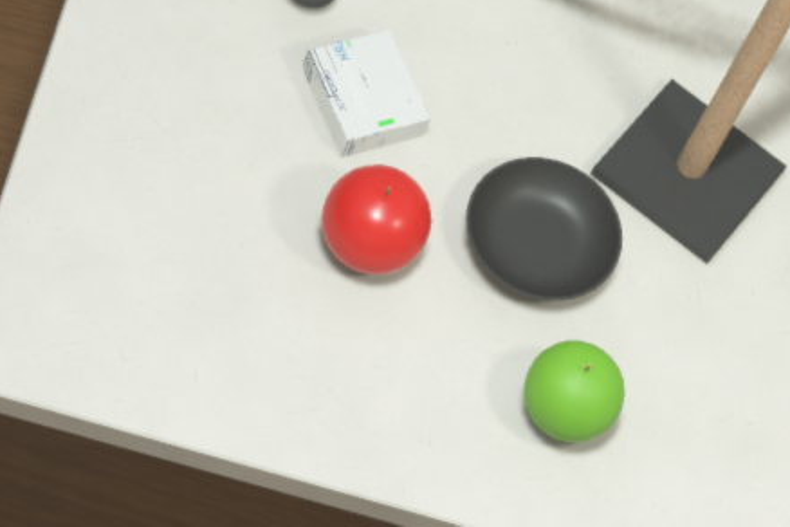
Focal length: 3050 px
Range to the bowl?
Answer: 2.29 m.
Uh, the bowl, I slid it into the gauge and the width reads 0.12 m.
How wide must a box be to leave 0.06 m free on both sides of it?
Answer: 0.24 m.
